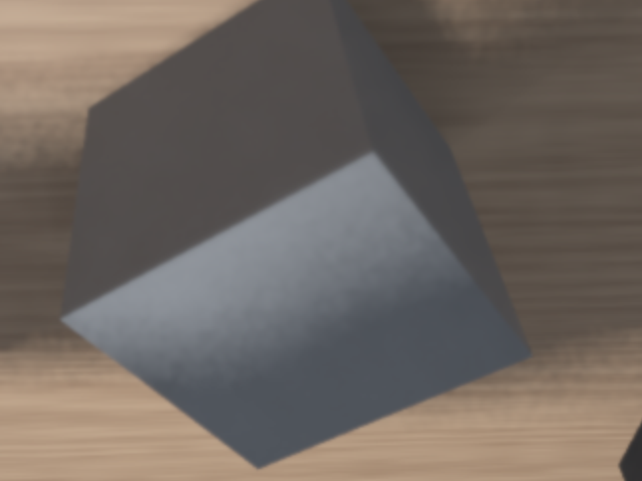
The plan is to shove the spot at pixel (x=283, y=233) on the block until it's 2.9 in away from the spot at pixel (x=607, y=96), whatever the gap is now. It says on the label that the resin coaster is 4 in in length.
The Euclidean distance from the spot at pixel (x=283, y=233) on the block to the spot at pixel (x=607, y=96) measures 2.2 in.
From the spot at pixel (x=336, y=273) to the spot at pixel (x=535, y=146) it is 1.9 in.
